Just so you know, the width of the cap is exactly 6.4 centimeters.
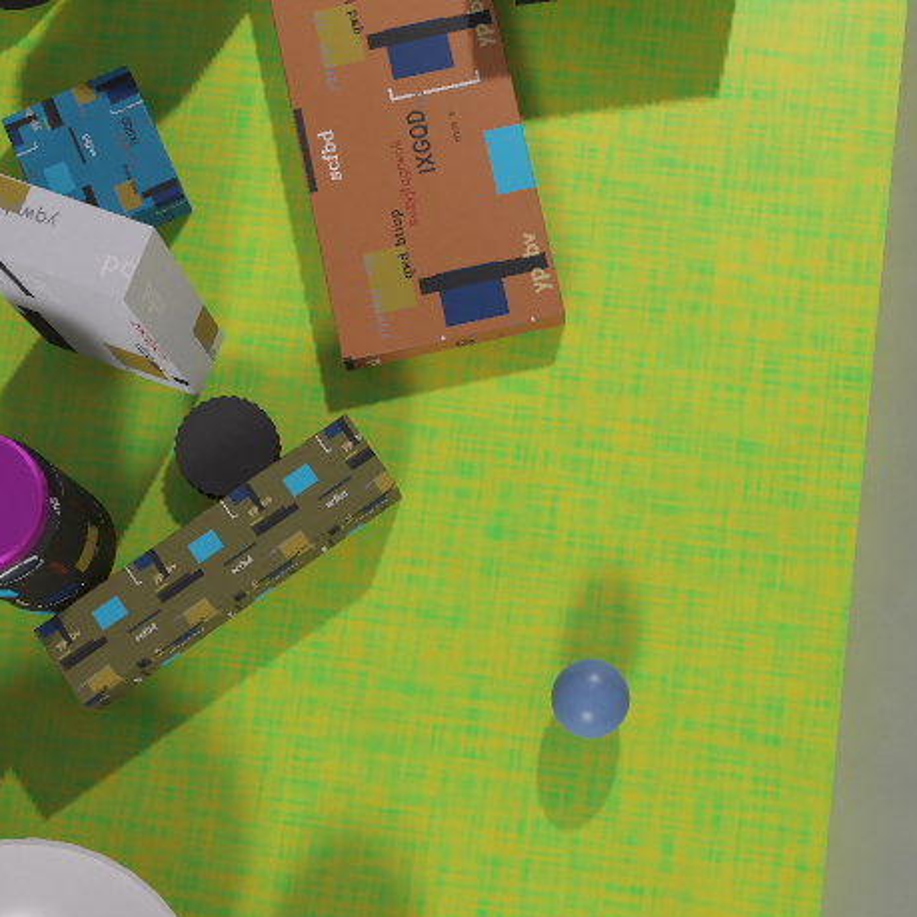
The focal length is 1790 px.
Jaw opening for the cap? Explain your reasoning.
Actual size = 6.4 cm (your figure)
So the width is 6.4 cm.
